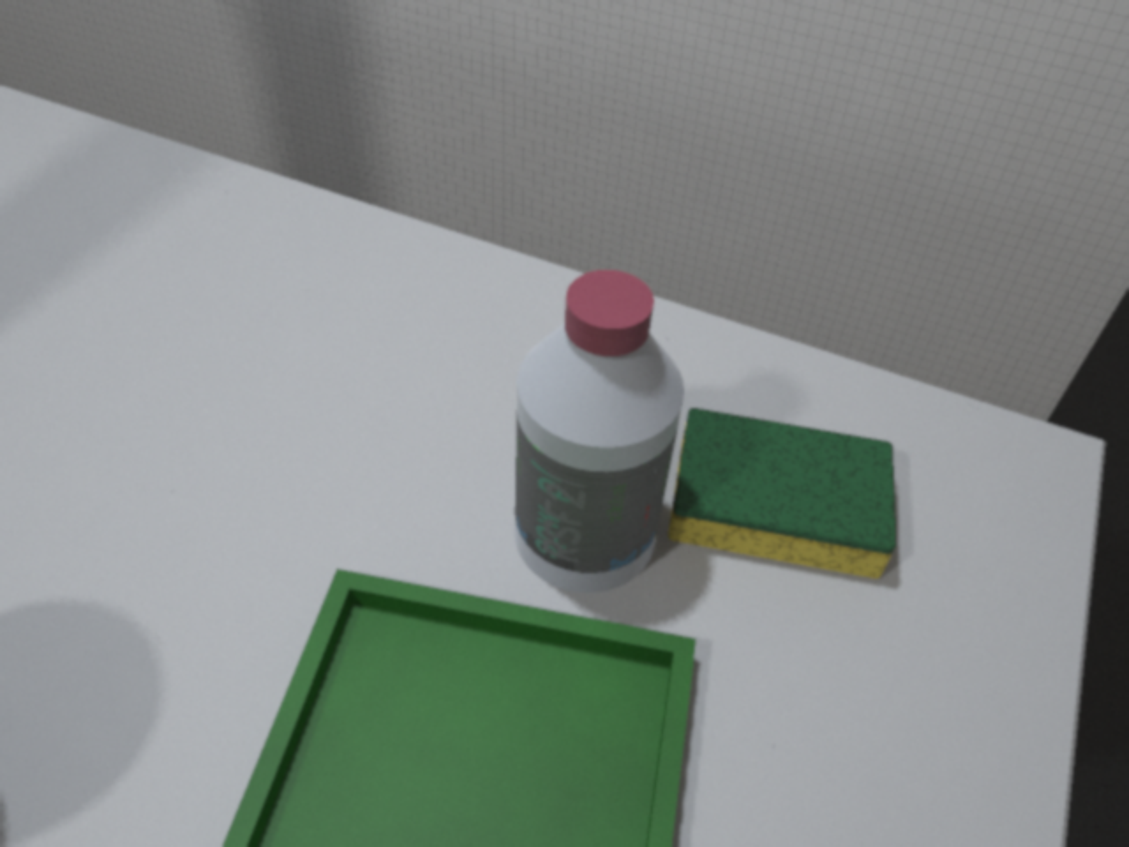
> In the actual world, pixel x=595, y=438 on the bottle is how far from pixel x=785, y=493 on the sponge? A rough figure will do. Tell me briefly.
About 12 centimetres.
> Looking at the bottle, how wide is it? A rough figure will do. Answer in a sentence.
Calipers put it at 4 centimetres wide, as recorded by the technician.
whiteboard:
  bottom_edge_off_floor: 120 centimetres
The stated value is 4 centimetres.
